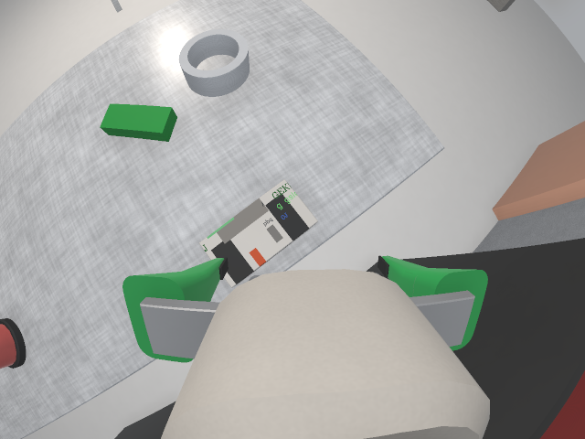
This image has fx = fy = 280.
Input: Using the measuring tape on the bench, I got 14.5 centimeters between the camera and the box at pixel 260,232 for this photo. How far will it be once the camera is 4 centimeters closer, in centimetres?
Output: 10.5
